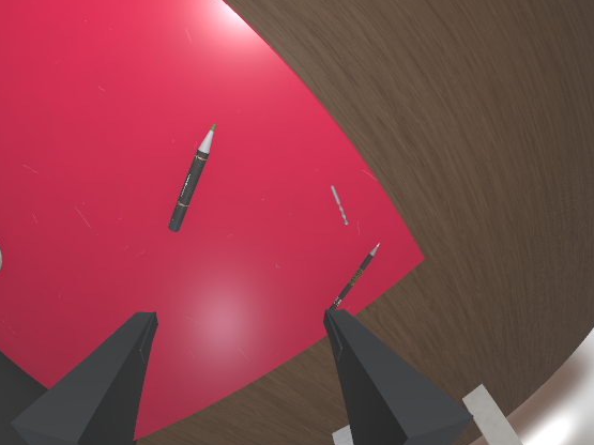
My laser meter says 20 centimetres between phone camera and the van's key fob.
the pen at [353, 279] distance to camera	43 centimetres
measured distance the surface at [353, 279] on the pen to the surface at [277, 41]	94 centimetres
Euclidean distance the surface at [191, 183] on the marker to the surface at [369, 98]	100 centimetres
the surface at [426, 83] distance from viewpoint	114 centimetres
